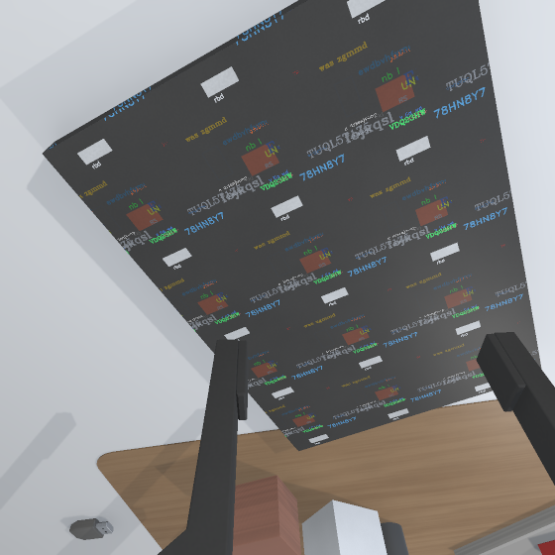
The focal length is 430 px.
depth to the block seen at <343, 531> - 13.2in
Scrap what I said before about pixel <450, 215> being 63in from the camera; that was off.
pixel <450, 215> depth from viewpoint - 7.1in
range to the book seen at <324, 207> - 6.9in
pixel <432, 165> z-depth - 6.5in
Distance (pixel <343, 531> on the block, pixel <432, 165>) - 11.5in
